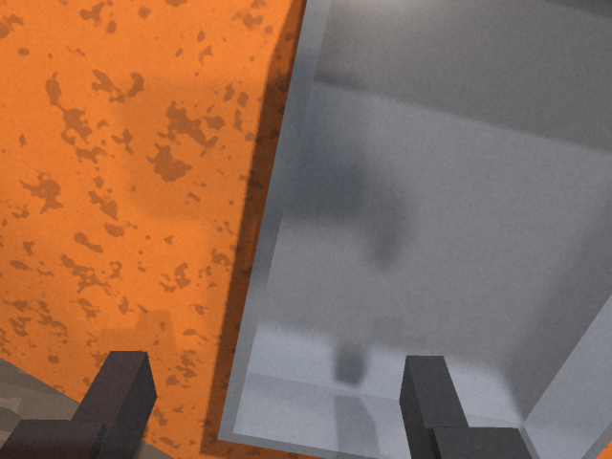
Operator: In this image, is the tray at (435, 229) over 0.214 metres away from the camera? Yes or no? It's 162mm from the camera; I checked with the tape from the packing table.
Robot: No.
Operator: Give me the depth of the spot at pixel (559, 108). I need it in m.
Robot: 0.141 metres.
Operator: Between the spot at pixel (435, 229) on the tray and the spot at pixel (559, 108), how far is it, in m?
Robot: 0.057 metres.
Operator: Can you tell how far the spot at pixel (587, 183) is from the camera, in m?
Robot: 0.152 metres.
